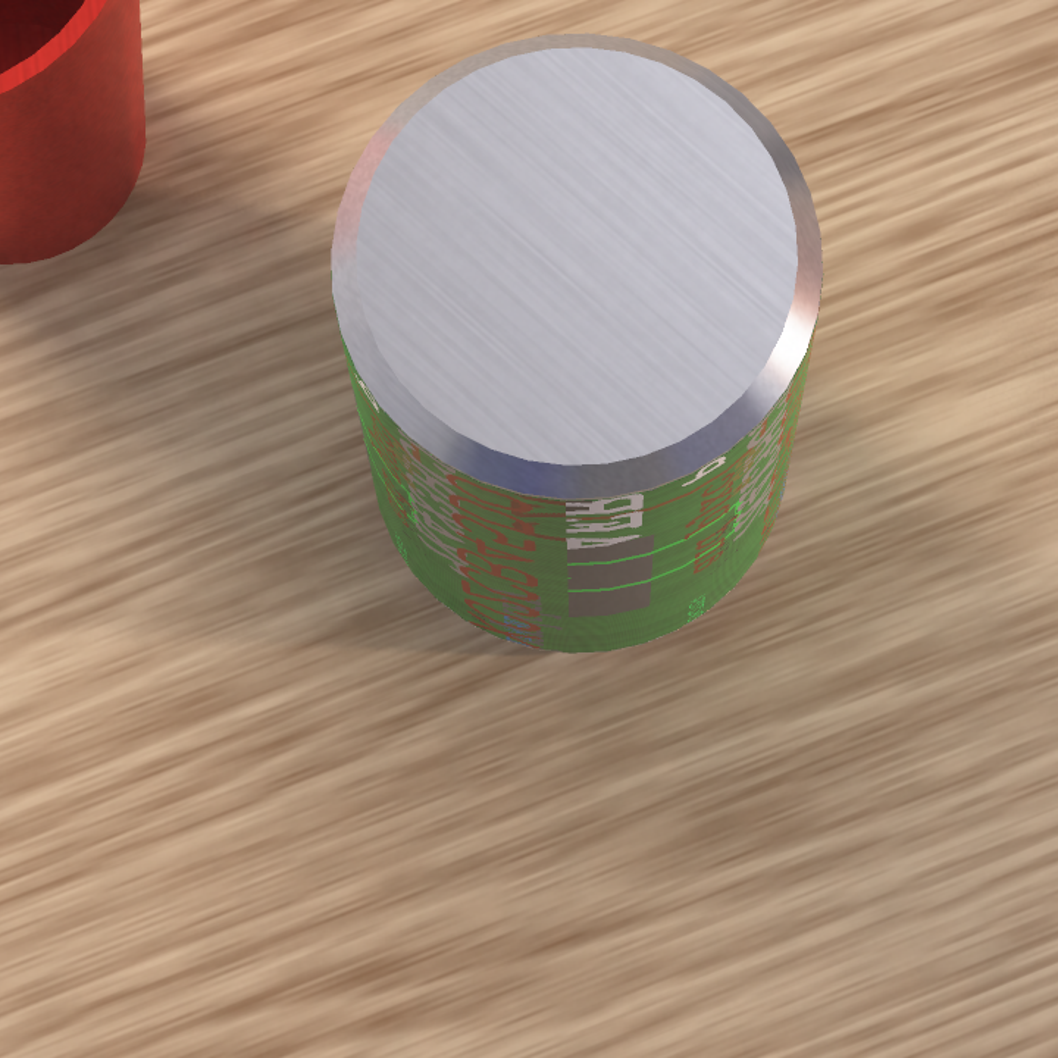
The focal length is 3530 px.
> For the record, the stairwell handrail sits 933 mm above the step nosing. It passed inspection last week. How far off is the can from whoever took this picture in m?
0.523
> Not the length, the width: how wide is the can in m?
0.072
